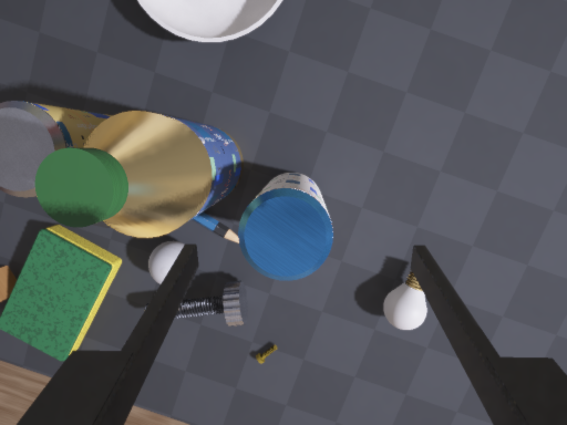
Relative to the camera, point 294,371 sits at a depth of 37.1 centimeters.
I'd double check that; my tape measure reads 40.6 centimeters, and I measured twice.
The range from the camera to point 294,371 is 40.6 centimeters.
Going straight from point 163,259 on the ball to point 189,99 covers 15.2 centimeters.
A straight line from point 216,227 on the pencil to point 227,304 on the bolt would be 7.4 centimeters long.
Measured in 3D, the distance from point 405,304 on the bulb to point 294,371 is 14.2 centimeters.
